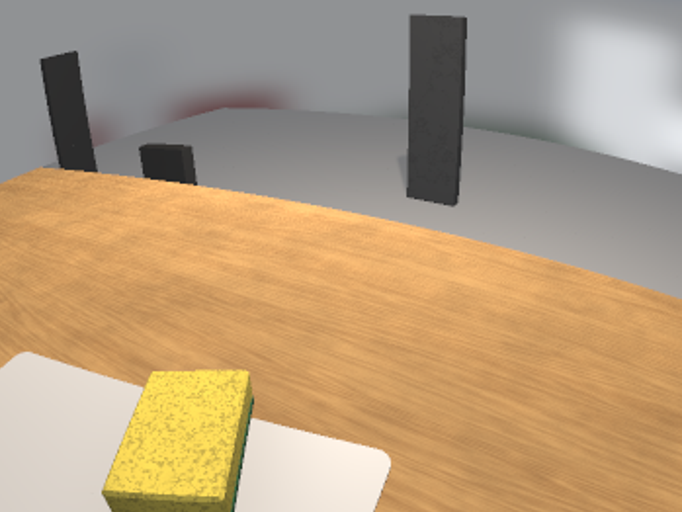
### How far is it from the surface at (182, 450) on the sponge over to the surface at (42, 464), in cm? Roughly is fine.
About 10 cm.

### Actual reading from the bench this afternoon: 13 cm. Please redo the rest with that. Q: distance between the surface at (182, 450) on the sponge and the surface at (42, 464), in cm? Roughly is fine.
Based on your figure, 13 cm.

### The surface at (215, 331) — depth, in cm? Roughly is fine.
47 cm.

